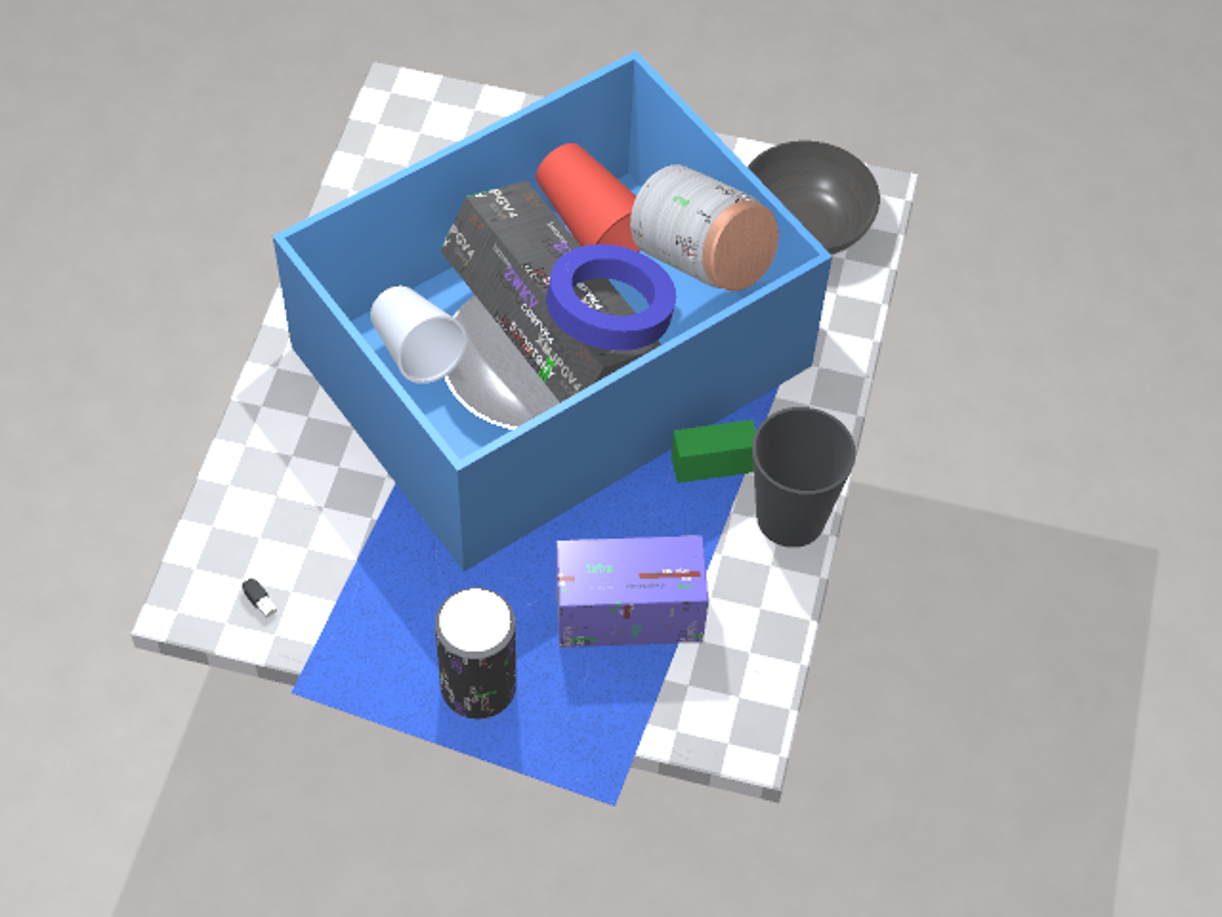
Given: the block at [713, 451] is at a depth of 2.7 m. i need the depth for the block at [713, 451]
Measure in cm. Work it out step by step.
Depth ≈ 270.0 cm, as given
So the depth is 270.0 cm.
